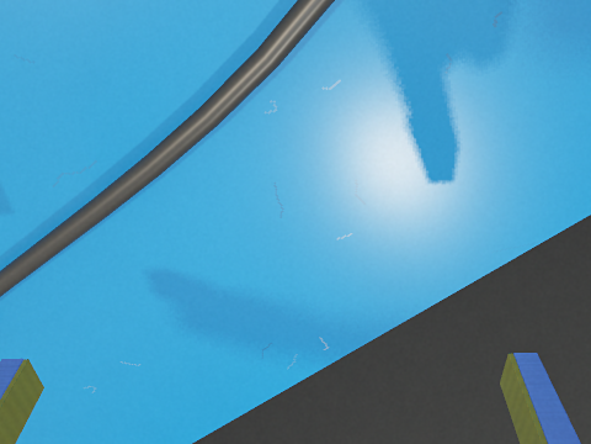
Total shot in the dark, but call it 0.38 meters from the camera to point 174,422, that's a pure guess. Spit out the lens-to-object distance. Looks like 0.209 meters.
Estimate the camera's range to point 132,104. Roughly 0.129 meters from the viewpoint.
